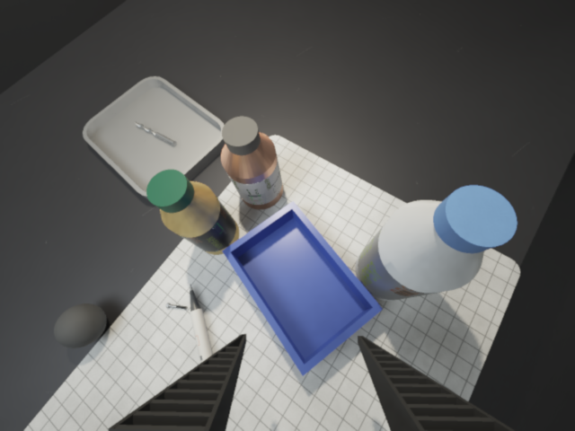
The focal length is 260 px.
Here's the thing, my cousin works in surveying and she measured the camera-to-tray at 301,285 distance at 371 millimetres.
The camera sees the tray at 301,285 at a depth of 371 millimetres.
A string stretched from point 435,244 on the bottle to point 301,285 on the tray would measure 217 millimetres.
